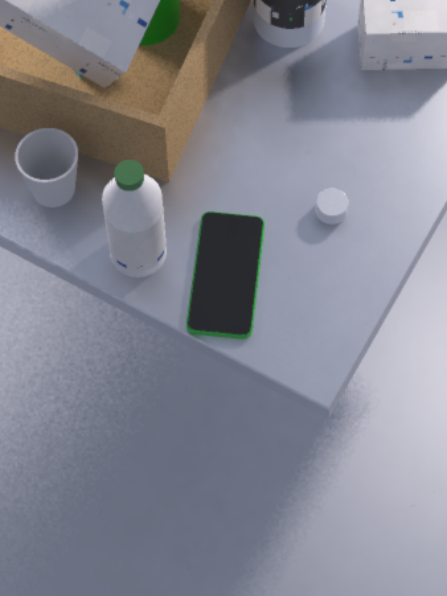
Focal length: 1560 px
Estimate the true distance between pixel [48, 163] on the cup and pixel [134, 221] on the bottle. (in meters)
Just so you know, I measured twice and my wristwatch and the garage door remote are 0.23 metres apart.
0.2
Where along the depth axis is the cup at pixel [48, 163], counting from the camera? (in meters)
1.78
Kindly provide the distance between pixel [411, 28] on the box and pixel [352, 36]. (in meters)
0.11
